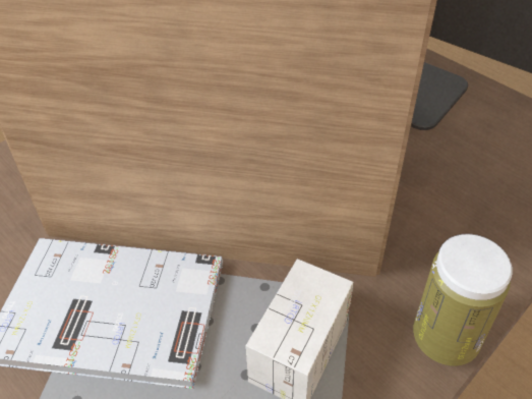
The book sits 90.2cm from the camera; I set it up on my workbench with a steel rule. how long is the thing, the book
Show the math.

Depth ~ 90.2 cm (from the question)
Edge pixels: (7, 299), (208, 323)
Size in the image = sqrt((208 - 7)**2 + (323 - 299)**2) = 202 px
Focal length ~ 580 px
Real size = depth * size in the image / focal length = 90.2 * 202 / 580 = 31.4 cm
